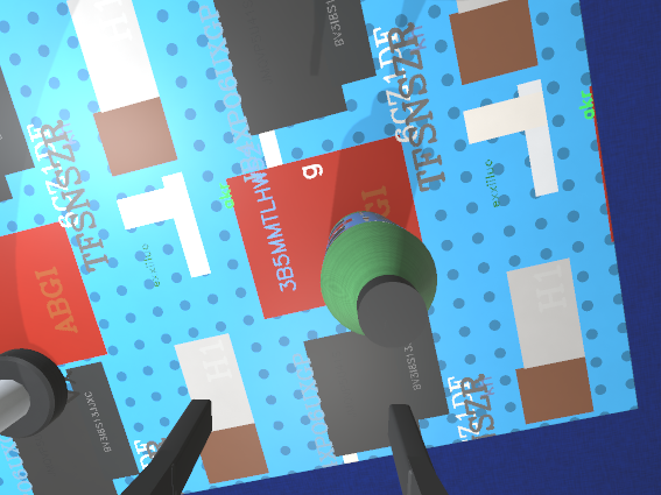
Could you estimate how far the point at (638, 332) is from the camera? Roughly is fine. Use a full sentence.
The distance from the camera to the point at (638, 332) is 117 cm.

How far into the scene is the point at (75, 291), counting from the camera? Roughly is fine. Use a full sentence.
The point at (75, 291) is at a depth of 35 cm.

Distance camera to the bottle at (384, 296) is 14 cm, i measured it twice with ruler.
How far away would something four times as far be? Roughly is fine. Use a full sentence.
That comes to 56 cm.

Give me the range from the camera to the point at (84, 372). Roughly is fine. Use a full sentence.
The camera sees the point at (84, 372) at a depth of 34 cm.

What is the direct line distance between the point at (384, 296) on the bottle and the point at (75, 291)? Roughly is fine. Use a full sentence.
From the point at (384, 296) on the bottle to the point at (75, 291) it is 32 cm.

